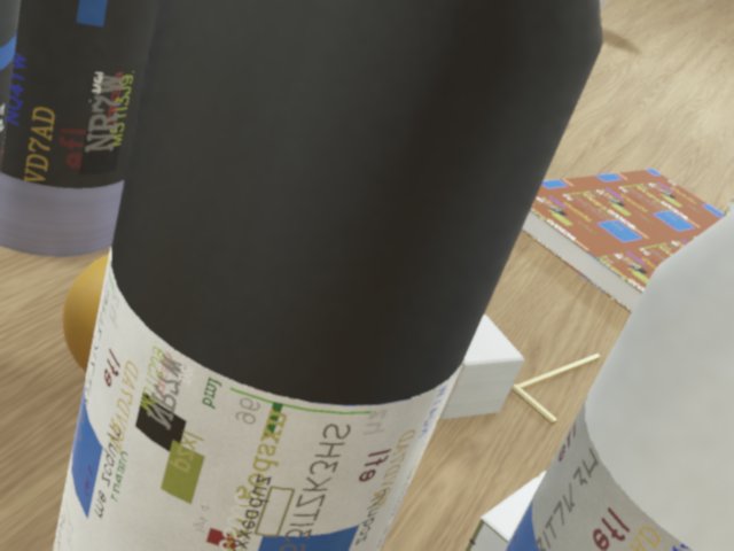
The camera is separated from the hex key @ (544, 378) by 20.2 in.
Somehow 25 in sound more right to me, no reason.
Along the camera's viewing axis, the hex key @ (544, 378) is 20.2 in out.
